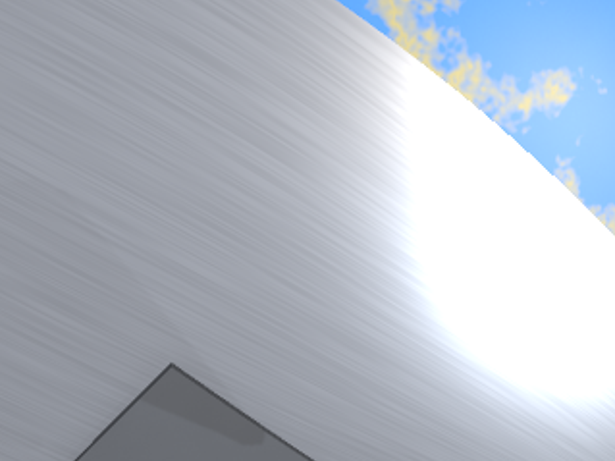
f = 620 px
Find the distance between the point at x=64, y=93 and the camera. roughly 4.6 inches
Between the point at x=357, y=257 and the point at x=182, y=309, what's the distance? roughly 1.7 inches
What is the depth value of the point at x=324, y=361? roughly 5.9 inches
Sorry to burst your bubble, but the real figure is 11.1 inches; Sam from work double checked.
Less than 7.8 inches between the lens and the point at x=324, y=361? no
